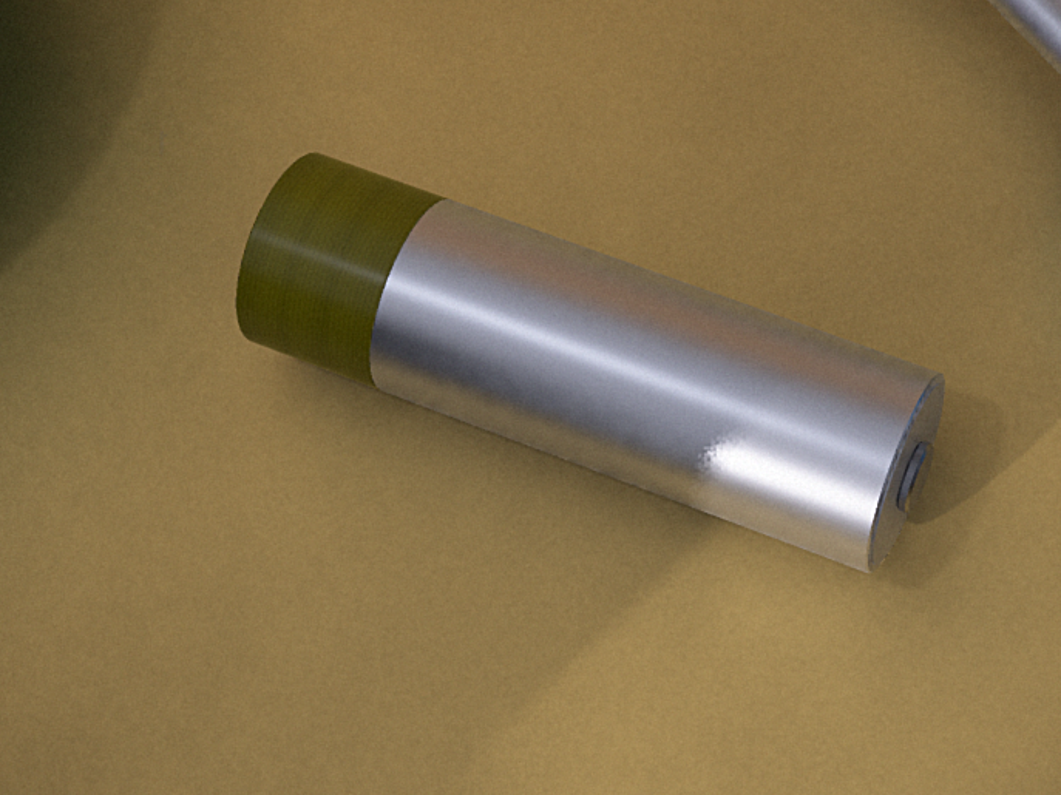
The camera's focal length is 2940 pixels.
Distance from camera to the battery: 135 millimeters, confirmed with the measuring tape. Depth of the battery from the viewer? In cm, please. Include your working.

Distance from the camera = 13.5 cm (as stated)
So the depth is 13.5 cm.
